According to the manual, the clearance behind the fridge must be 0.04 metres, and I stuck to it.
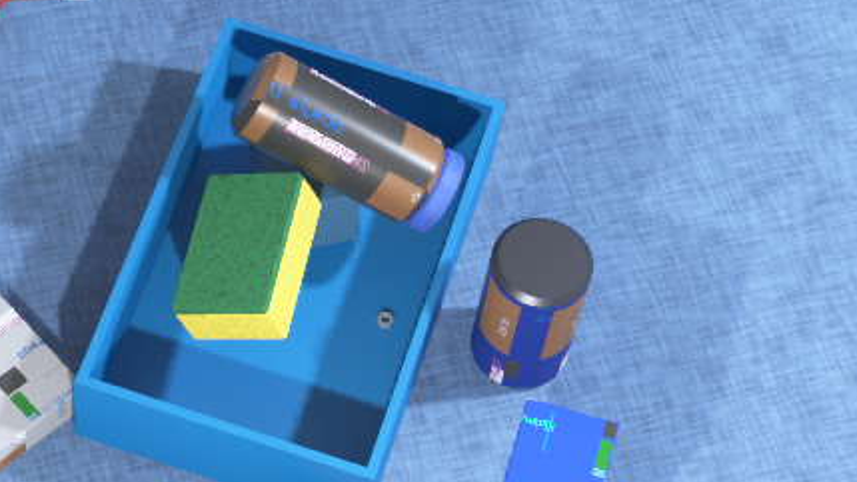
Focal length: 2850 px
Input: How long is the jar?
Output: 0.15 metres
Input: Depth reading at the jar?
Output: 1.84 metres
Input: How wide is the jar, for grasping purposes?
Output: 0.06 metres
